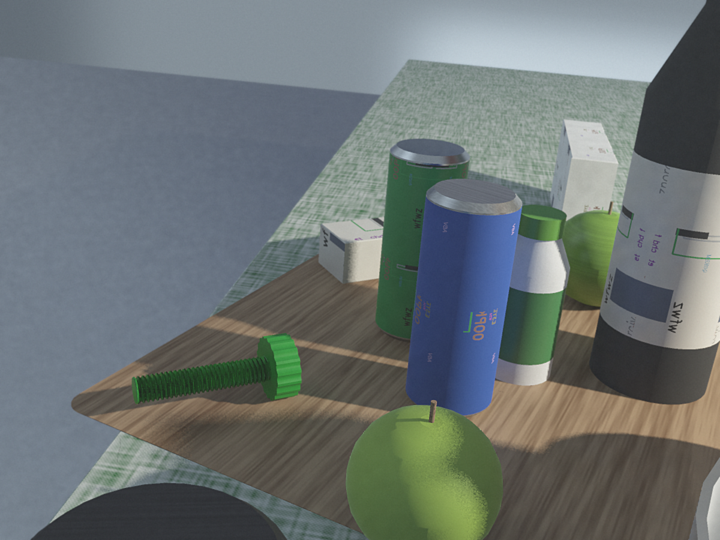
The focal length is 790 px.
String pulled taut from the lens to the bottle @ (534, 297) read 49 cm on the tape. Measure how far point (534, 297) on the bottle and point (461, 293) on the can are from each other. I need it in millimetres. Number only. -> 74
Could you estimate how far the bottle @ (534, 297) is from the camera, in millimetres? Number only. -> 490
